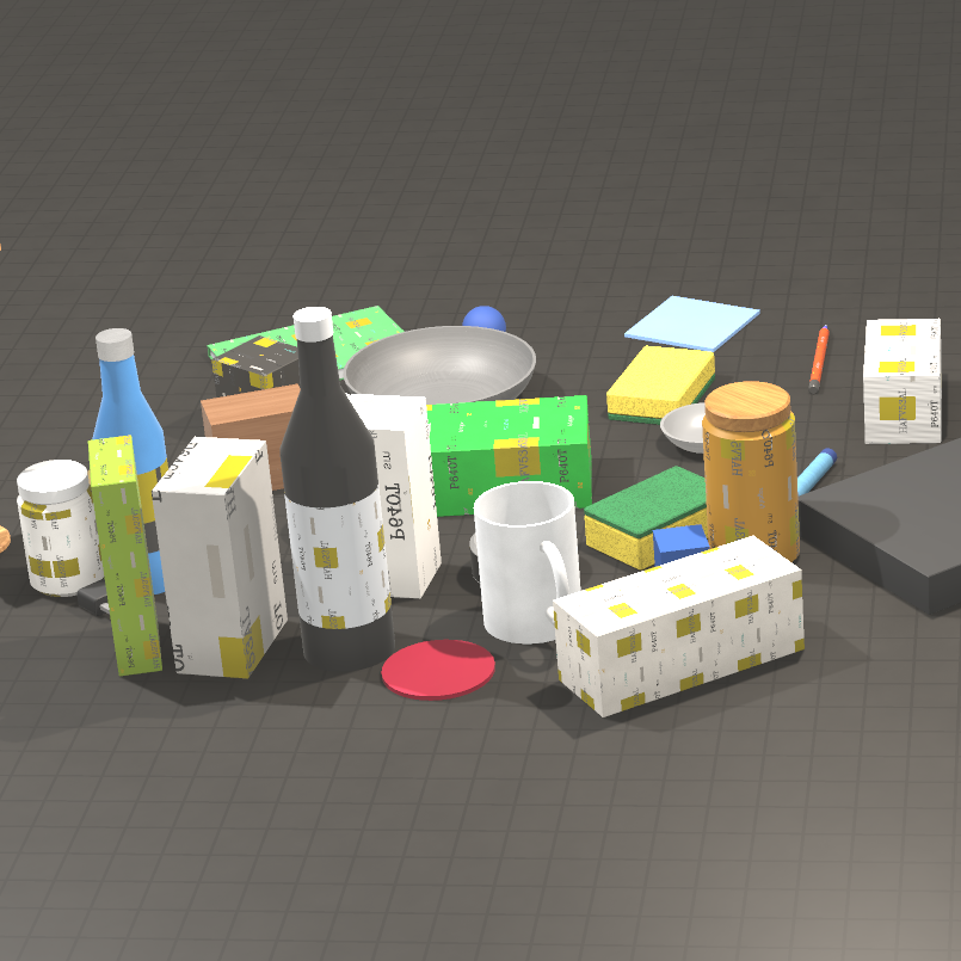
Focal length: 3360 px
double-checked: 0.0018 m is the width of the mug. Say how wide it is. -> It looks closer to 0.08 m, so I'd double-check that 0.0018 m.
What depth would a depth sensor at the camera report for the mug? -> 2.72 m
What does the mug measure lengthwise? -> 0.14 m
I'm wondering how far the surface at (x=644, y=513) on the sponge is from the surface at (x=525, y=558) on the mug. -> 0.18 m
